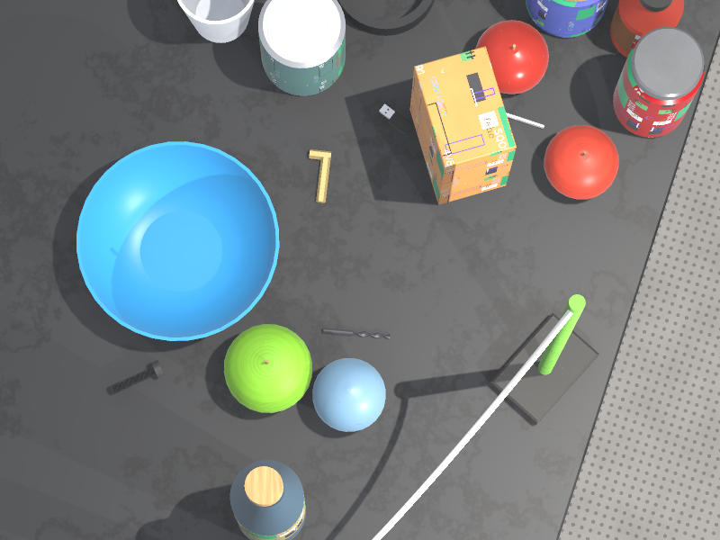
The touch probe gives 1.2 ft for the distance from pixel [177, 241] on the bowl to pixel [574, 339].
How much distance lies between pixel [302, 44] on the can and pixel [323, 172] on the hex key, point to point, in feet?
approx. 0.5 ft
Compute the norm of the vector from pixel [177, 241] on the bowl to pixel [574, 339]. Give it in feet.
1.2 ft
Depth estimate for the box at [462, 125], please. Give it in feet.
approx. 8.1 ft
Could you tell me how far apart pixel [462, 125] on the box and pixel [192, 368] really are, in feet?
approx. 1.1 ft
